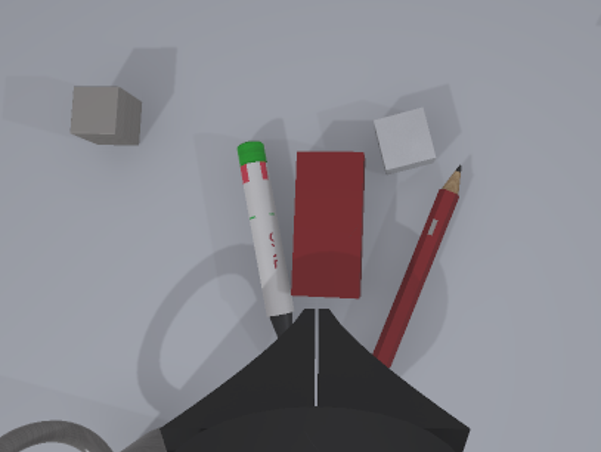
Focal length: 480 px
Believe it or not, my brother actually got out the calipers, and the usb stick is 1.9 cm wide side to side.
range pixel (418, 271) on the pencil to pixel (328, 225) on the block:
5.1 cm
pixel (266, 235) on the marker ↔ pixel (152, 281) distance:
7.5 cm
